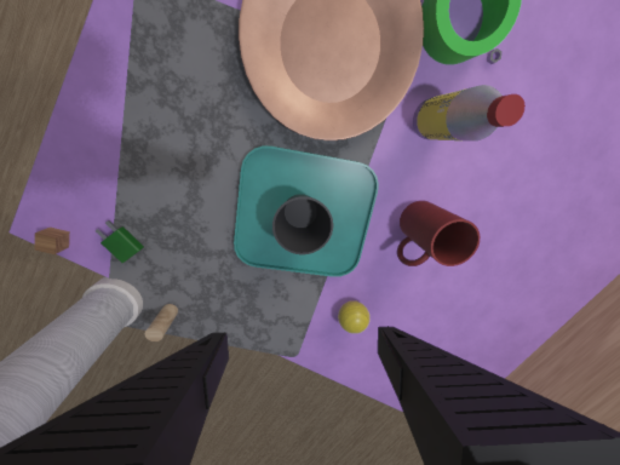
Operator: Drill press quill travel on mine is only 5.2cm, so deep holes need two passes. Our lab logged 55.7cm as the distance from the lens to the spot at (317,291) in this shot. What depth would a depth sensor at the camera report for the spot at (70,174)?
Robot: 44.7cm
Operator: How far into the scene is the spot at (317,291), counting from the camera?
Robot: 55.7cm
